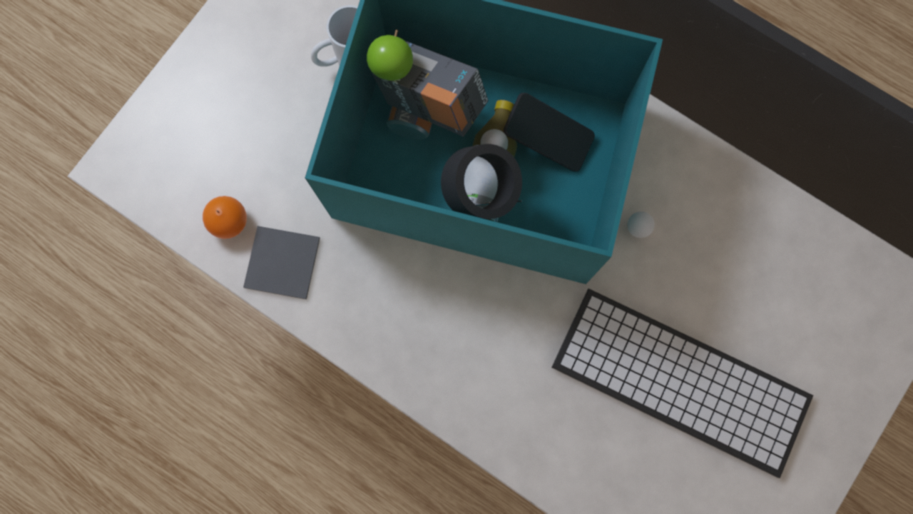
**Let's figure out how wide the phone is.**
2.7 inches

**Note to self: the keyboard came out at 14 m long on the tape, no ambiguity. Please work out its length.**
14 m can't be right. It looks like about 14 inches.

